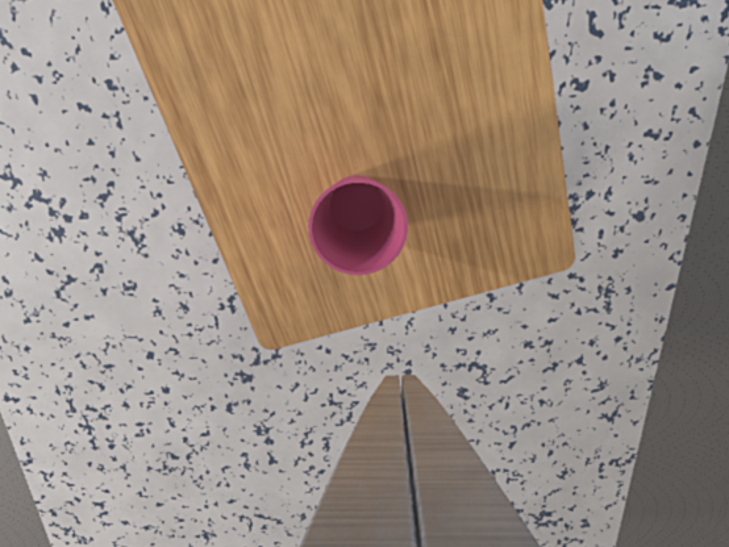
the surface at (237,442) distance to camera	59.3 cm
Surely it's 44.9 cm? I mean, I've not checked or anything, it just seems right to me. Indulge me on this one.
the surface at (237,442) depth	59.3 cm
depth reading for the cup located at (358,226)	49.6 cm
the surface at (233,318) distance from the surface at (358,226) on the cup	17 cm
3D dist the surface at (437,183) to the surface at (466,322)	15.9 cm
